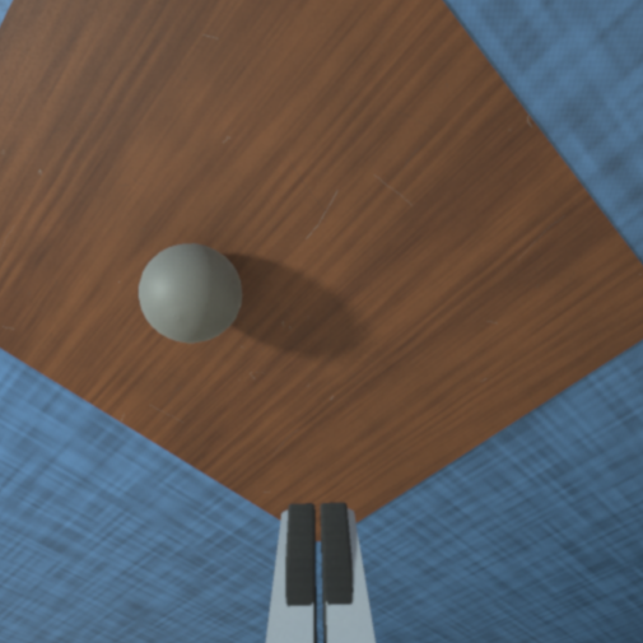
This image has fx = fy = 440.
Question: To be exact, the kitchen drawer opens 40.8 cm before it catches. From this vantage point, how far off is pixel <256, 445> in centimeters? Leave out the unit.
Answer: 26.4

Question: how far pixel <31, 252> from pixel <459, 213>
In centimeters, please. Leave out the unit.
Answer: 19.8

